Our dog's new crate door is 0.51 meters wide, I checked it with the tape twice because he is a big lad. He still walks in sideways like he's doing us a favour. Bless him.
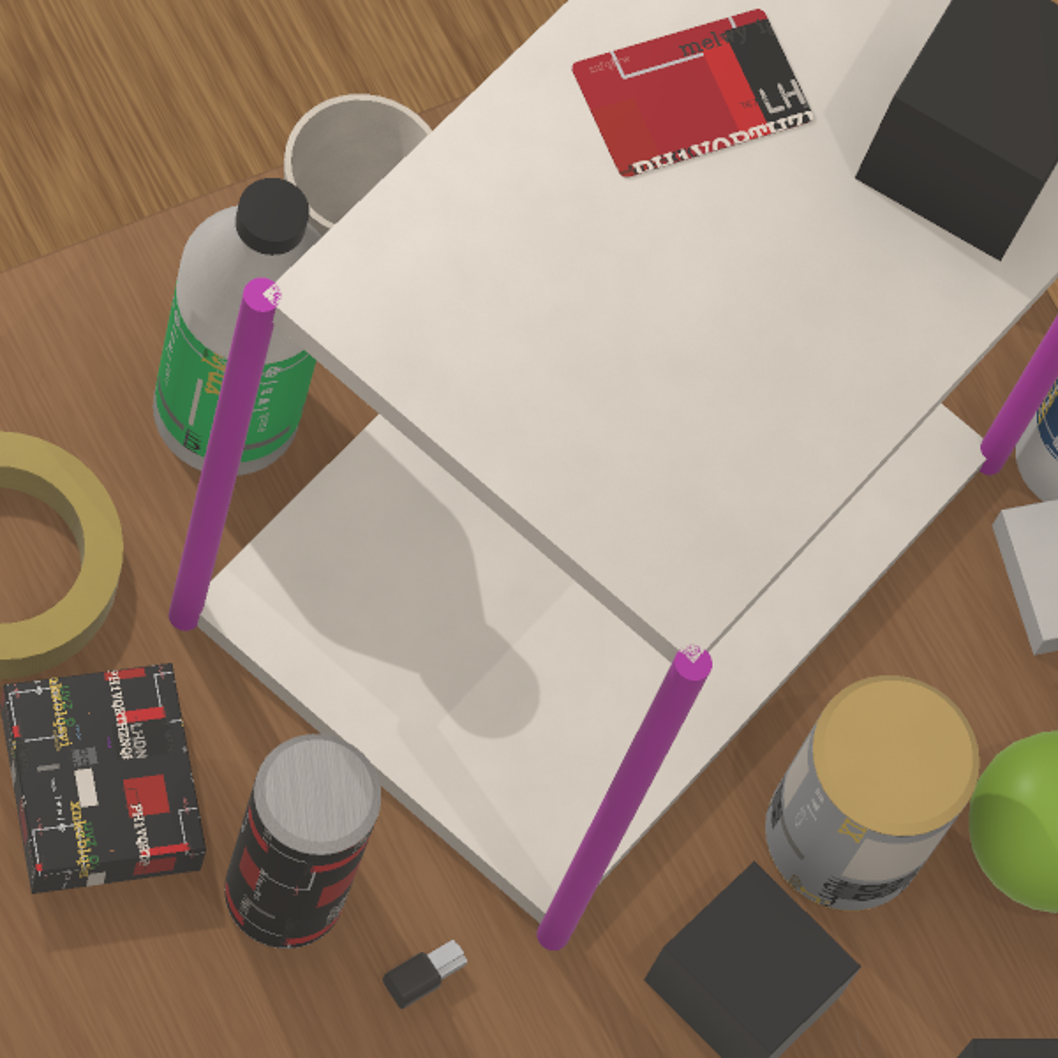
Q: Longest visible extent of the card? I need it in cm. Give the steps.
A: Distance from the camera: about 187.1 cm
Edge pixels: (597, 121), (787, 63)
Apparent size = sqrt((787 - 597)^2 + (121 - 63)^2) = 199 px
Focal length: about 4670 px
Actual size = distance from the camera * apparent size / focal length = 187.1 * 199 / 4670 = 8.0 cm
